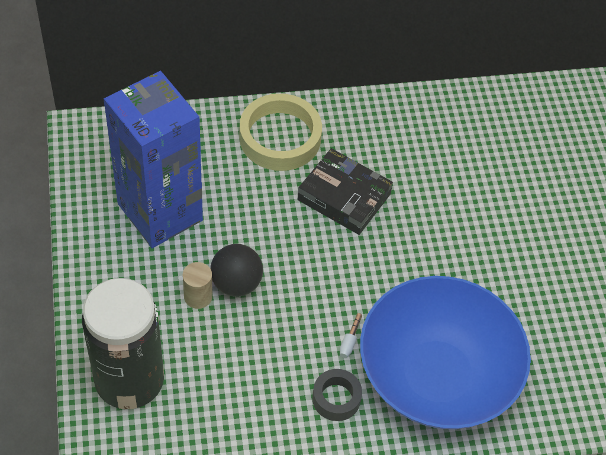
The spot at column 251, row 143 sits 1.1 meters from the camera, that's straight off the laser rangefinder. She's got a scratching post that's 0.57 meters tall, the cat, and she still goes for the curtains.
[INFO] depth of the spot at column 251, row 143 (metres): 1.1
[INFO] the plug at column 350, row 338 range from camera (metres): 1
